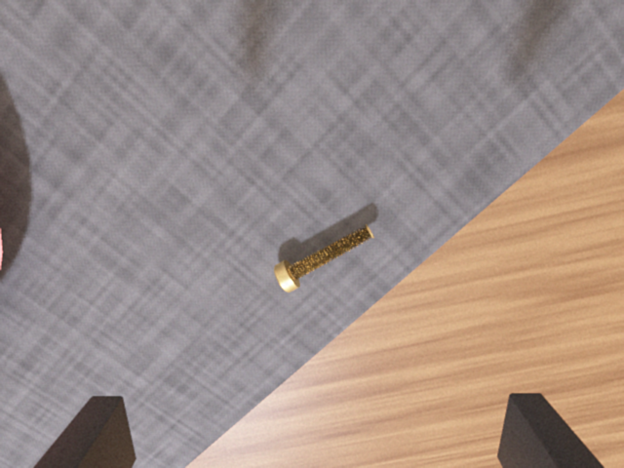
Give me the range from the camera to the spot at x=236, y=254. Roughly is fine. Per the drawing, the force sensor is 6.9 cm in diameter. 19 cm
